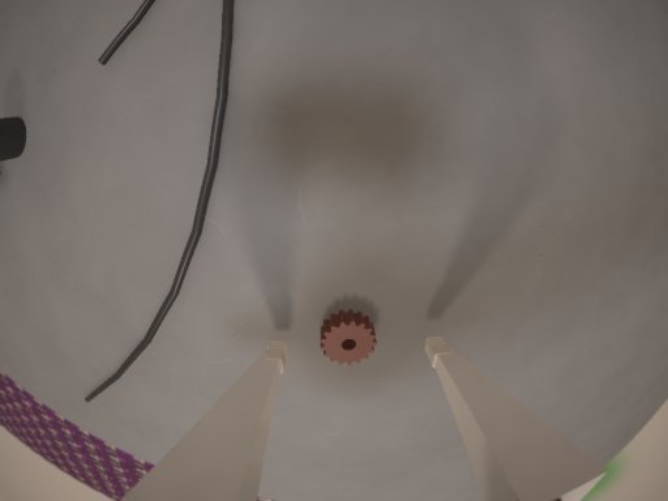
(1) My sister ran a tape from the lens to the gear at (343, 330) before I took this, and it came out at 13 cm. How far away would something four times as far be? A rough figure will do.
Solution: 52 cm
